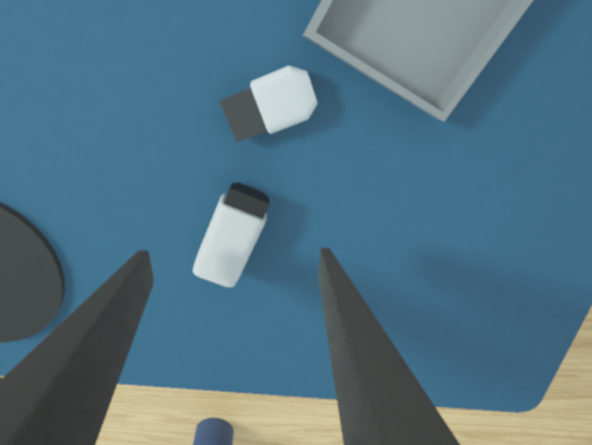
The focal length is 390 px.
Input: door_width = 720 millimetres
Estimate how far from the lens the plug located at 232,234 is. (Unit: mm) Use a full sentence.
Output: Seen from the camera, the plug located at 232,234 lies at a depth of 187 millimetres.
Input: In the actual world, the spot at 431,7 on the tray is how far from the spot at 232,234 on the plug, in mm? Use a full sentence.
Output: Measured point to point, the spot at 431,7 on the tray and the spot at 232,234 on the plug are 130 millimetres apart.
